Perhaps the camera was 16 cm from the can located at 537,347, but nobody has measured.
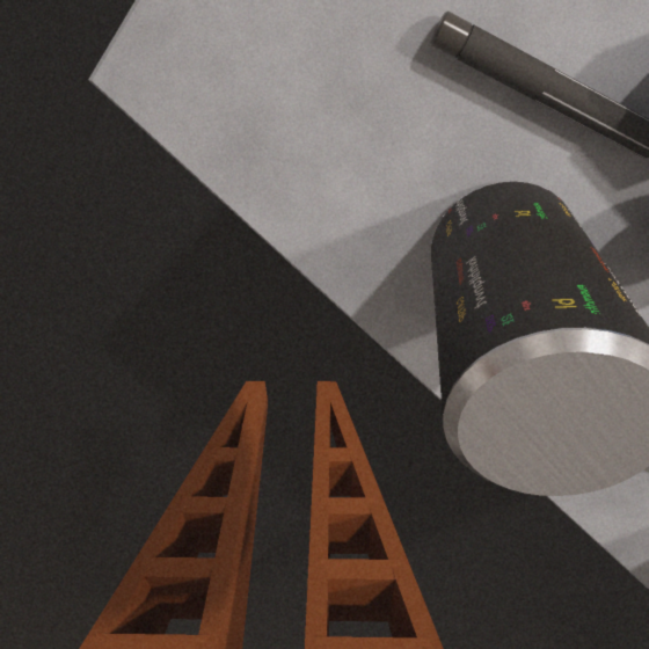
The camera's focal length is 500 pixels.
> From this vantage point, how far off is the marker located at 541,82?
19.1 cm
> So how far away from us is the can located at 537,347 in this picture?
13.1 cm
